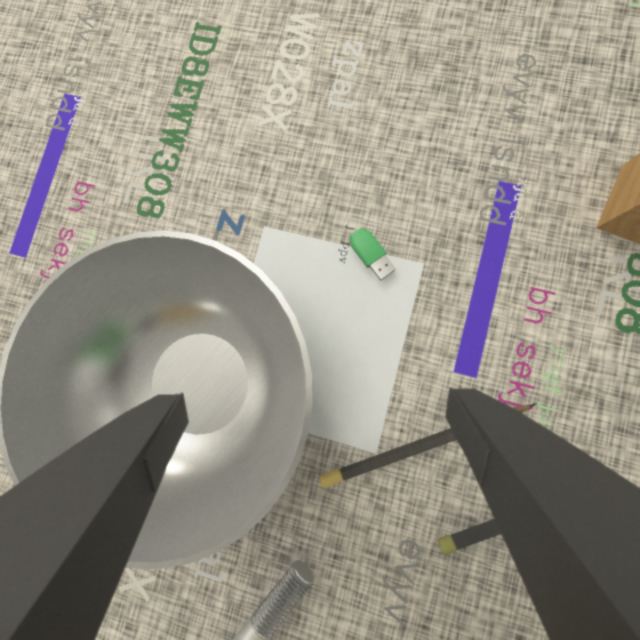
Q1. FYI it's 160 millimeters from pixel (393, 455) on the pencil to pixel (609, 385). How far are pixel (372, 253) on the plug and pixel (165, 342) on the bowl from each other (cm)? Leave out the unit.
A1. 17.5

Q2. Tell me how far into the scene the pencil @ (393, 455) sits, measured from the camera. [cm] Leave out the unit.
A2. 25.7

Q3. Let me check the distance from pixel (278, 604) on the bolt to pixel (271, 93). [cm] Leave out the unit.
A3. 38.5

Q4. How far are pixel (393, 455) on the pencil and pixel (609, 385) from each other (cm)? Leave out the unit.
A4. 16

